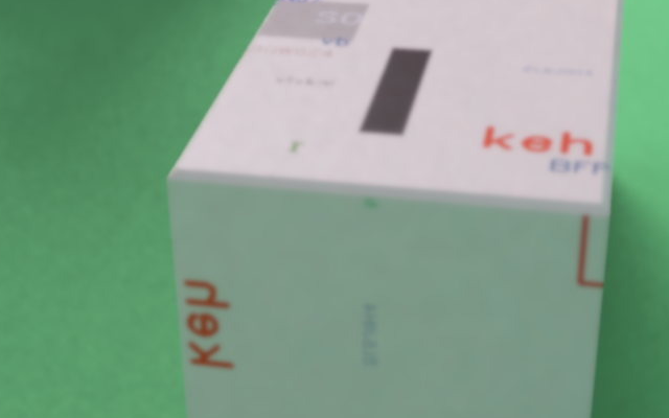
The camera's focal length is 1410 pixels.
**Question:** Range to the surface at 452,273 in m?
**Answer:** Somewhere near 0.129 meters.

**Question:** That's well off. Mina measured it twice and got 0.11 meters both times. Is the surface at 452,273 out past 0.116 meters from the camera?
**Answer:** no

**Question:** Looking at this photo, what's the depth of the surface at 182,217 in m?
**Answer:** 0.112 meters from the camera.

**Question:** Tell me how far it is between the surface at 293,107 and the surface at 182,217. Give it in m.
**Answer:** I get 0.015 meters.

